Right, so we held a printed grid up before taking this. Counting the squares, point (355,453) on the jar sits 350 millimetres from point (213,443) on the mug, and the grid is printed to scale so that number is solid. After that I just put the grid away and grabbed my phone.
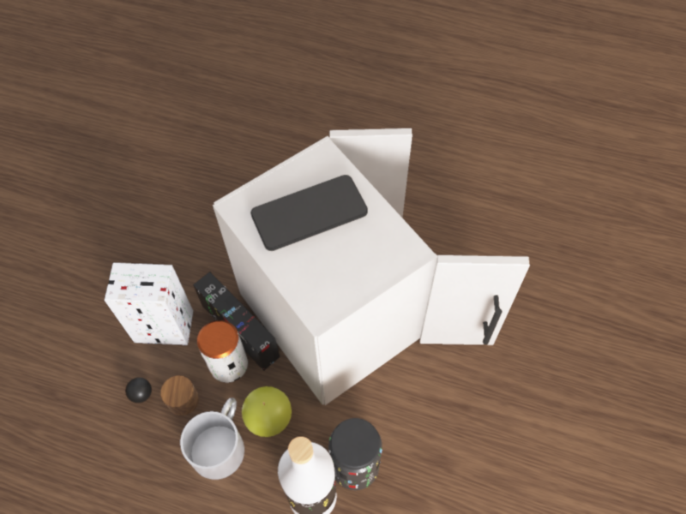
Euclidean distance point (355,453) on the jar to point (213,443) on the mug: 350 millimetres
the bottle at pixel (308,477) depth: 1171 millimetres
